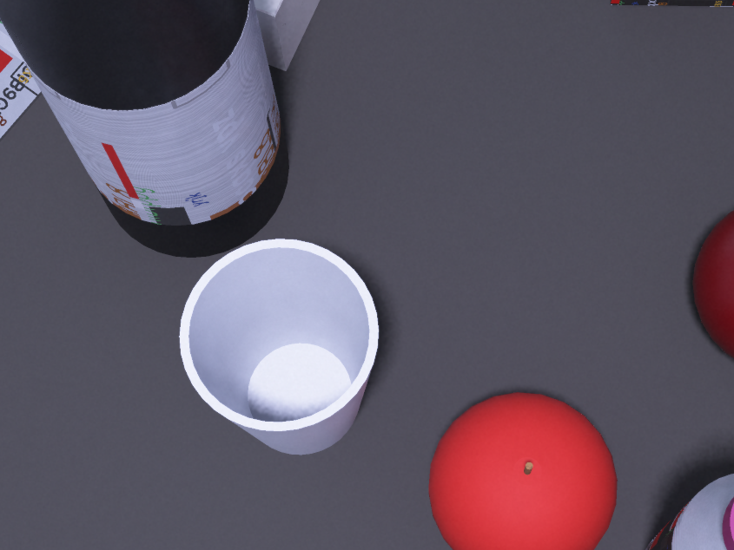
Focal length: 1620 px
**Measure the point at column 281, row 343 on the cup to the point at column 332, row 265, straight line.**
0.088 metres

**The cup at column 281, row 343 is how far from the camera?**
0.623 metres

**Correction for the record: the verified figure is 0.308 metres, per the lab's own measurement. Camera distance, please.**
0.308 metres

